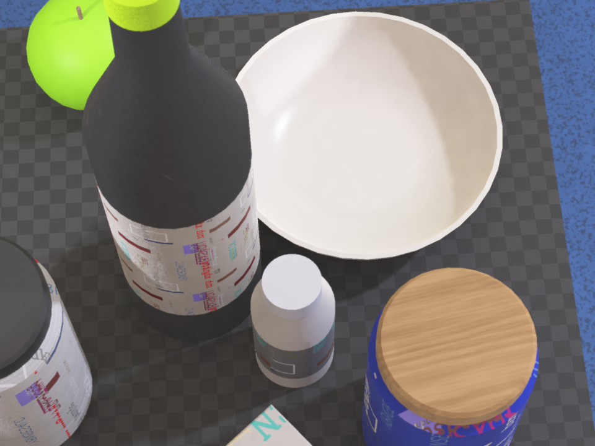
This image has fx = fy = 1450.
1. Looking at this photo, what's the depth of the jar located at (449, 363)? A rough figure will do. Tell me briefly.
It's about 26 inches away.
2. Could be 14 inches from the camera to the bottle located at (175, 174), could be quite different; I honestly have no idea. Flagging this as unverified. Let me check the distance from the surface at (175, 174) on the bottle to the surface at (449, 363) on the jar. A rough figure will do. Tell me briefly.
Around 6 inches, point to point.
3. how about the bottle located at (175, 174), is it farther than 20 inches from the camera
yes
